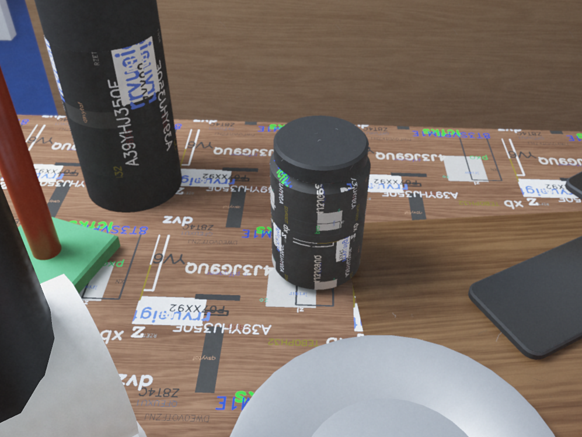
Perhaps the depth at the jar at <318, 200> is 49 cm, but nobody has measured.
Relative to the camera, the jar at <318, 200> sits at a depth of 41 cm.
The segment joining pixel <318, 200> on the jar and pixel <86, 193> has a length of 26 cm.
